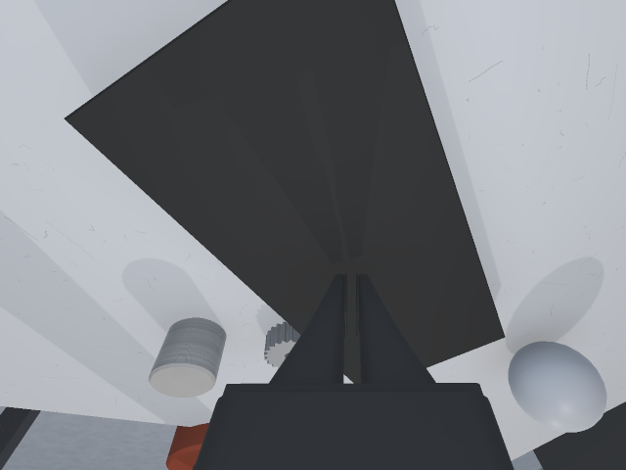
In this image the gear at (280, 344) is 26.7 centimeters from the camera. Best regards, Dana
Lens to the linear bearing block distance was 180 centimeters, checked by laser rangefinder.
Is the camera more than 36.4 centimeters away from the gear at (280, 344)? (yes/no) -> no
